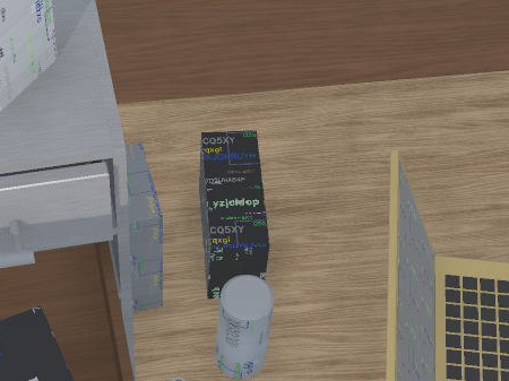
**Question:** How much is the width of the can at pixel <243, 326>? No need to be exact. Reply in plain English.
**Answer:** About 0.05 m across.

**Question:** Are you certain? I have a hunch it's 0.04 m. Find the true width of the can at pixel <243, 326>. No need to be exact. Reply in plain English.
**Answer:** I'd estimate 0.05 m.

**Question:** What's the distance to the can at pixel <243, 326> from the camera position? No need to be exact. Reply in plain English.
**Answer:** Approximately 1.12 m.

